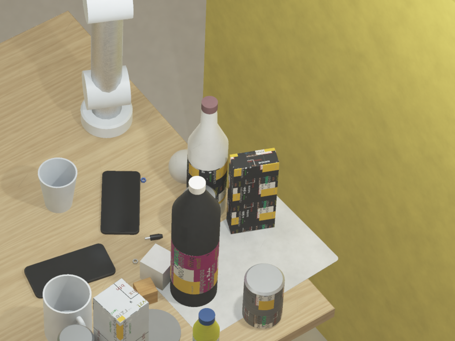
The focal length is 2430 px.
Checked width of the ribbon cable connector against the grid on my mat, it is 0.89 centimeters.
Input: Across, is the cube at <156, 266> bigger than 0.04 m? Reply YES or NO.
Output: YES
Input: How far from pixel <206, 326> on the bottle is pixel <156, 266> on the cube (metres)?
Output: approx. 0.22 m
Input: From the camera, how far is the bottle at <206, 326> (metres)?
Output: approx. 4.33 m
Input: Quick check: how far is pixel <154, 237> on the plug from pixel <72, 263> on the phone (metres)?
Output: approx. 0.17 m
